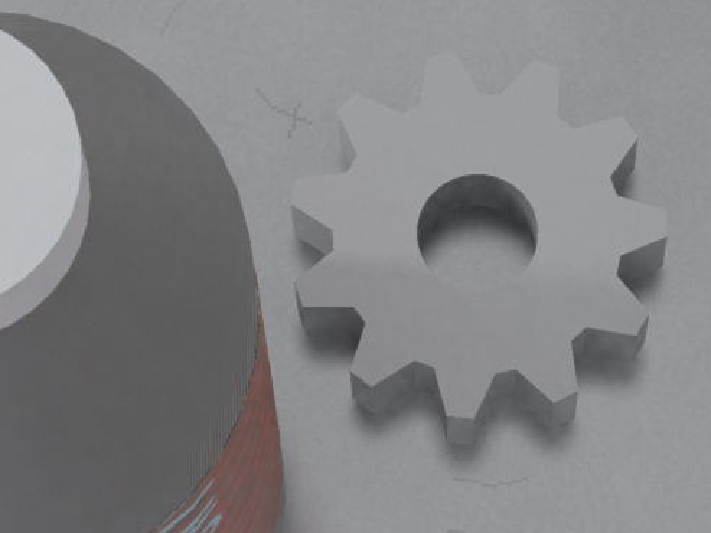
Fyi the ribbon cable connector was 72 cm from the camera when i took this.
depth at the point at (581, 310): 70 cm
